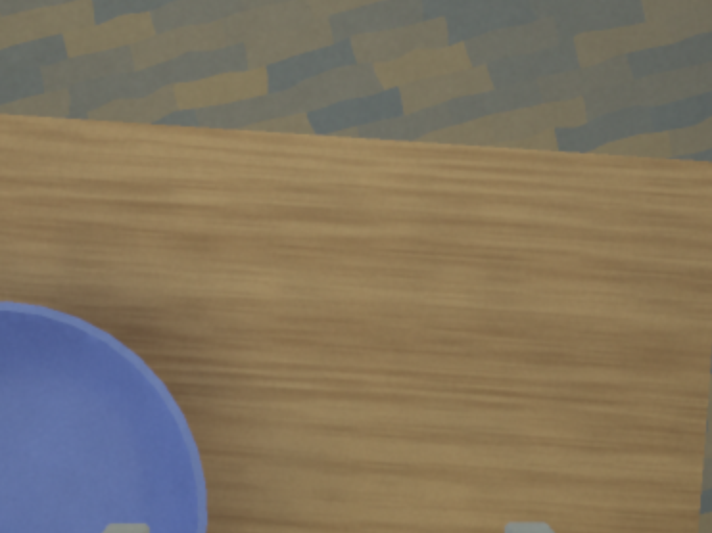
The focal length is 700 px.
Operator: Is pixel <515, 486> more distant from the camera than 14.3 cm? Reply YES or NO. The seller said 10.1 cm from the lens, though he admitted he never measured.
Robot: YES.
